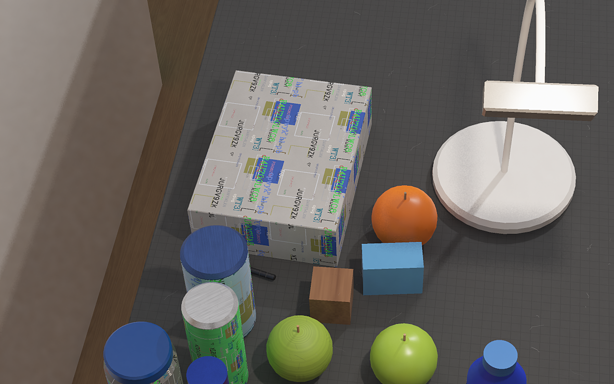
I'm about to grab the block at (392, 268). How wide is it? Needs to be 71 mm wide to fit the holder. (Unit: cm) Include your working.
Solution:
Depth: about 128.7 cm
Opposite edges: (361, 269), (423, 267)
Apparent span = sqrt((423 - 361)^2 + (269 - 267)^2) = 62 px
Focal length: about 1260 px
Real span = depth * apparent span / focal length = 128.7 * 62 / 1260 = 6.3 cm
